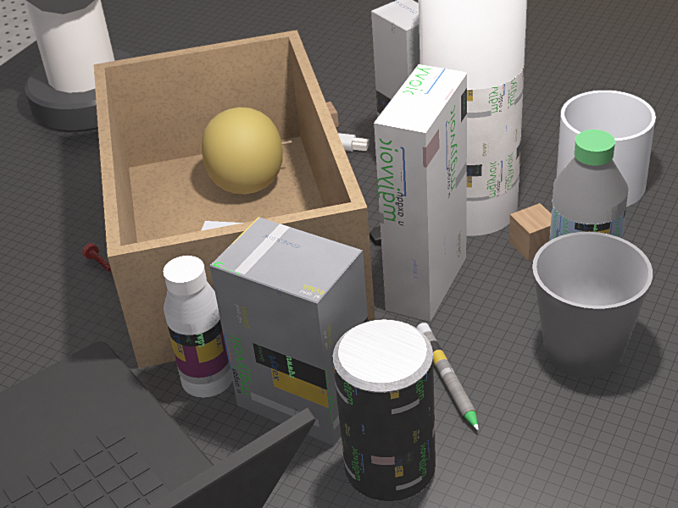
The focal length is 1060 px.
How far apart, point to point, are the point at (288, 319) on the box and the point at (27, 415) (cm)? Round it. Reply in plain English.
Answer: Around 24 centimetres.
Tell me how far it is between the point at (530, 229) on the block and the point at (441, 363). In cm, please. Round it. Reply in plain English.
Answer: I get 16 centimetres.
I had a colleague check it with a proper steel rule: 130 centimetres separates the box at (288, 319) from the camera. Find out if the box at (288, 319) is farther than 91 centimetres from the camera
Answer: yes
